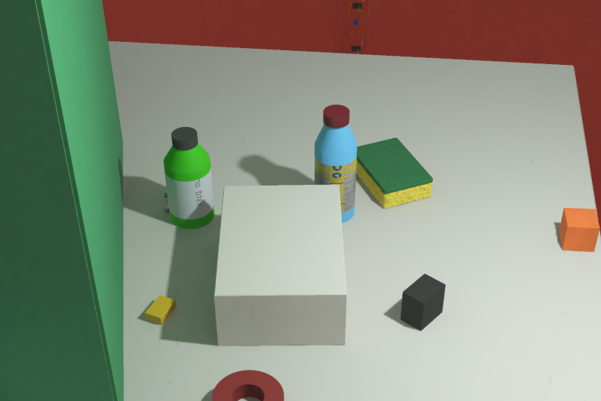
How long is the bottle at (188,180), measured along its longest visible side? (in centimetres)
I'd say 12.6 cm.
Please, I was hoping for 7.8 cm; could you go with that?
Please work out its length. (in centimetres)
Estimated 12.6 cm.
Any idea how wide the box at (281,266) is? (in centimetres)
I'd say 13.2 cm.
